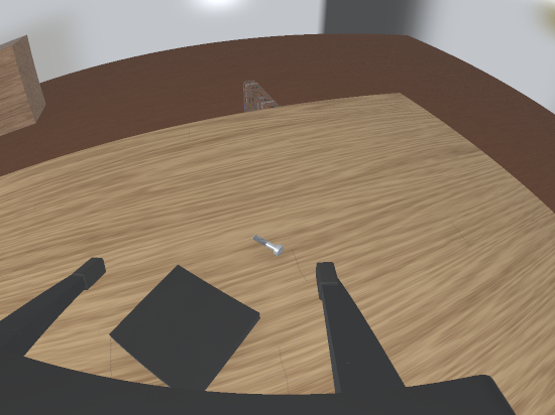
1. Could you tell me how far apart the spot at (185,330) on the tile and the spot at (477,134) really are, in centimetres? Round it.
Roughly 285 centimeters.
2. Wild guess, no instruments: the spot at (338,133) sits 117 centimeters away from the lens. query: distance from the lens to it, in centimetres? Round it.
Approximately 42 centimeters.
